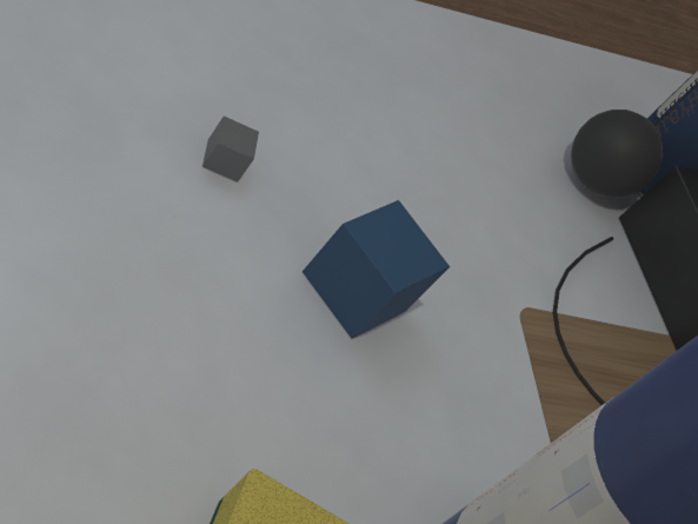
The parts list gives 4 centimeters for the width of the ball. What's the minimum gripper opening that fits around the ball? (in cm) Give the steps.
Physical size: about 4.0 cm (given)
Answer: 4.0 cm
